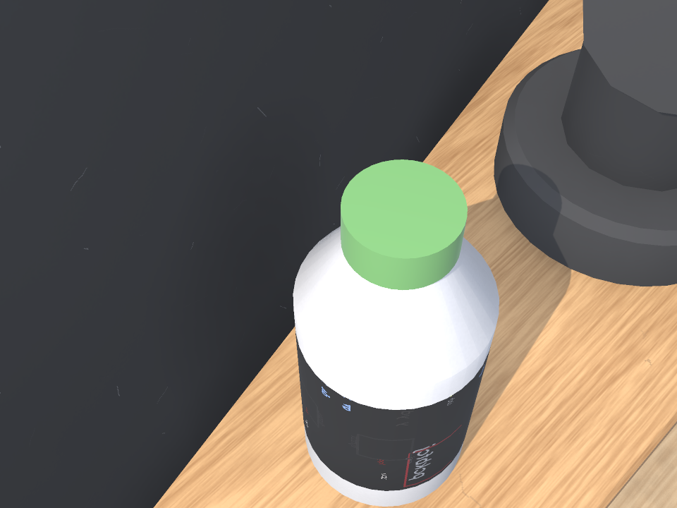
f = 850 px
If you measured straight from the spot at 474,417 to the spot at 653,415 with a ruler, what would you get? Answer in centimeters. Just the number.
6.4
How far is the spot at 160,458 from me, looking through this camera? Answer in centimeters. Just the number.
27.4
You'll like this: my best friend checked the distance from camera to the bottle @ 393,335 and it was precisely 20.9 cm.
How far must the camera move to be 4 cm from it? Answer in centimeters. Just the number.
16.9
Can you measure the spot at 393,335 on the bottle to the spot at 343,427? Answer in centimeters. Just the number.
4.7
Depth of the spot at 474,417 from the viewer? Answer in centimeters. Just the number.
30.4
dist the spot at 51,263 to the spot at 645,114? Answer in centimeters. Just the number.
20.8
